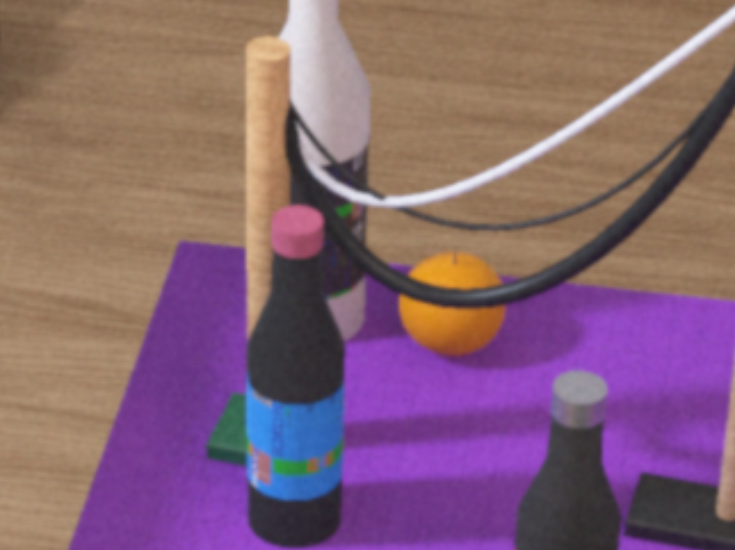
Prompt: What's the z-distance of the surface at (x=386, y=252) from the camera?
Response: 11.3 ft

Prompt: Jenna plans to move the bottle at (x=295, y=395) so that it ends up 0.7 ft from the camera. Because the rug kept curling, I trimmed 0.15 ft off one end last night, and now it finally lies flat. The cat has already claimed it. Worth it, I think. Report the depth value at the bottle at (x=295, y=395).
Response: 5.9 ft

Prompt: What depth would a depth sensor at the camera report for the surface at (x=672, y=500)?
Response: 6.2 ft

